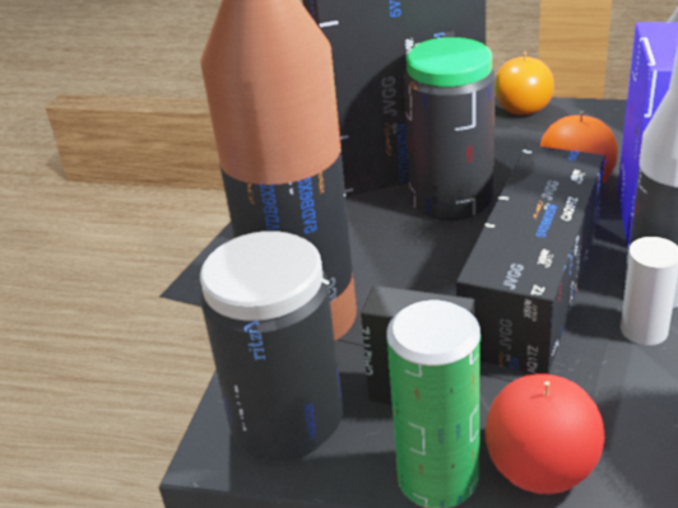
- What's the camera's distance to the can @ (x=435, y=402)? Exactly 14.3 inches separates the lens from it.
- 14.3 inches
